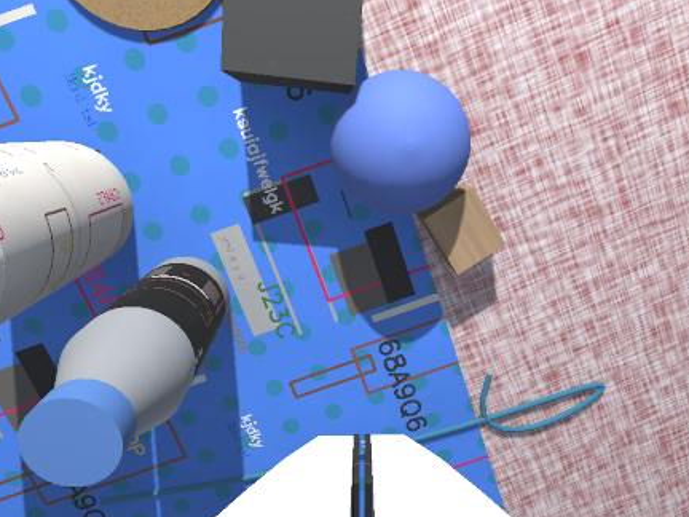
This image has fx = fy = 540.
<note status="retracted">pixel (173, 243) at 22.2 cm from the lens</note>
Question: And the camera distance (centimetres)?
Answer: 30 cm

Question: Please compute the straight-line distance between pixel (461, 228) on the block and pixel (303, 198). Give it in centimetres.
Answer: 8.6 cm

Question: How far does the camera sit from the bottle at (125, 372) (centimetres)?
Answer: 18.4 cm

